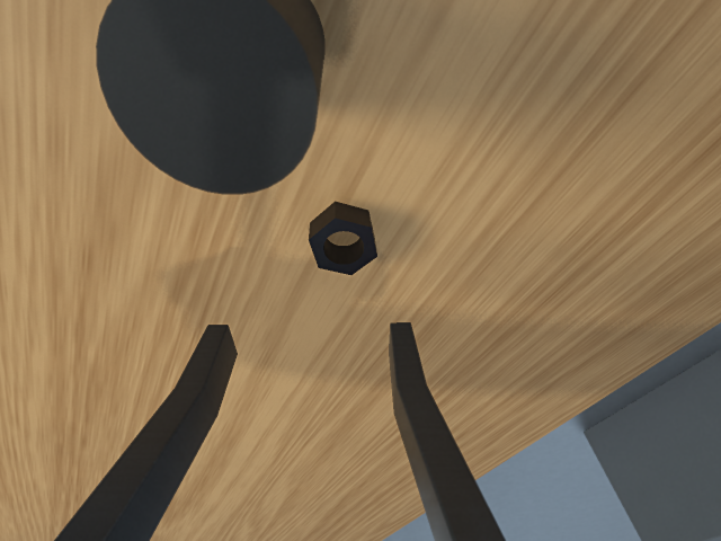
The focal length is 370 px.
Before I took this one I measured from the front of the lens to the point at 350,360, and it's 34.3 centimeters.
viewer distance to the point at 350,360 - 34.3 centimeters
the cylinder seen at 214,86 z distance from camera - 10.1 centimeters
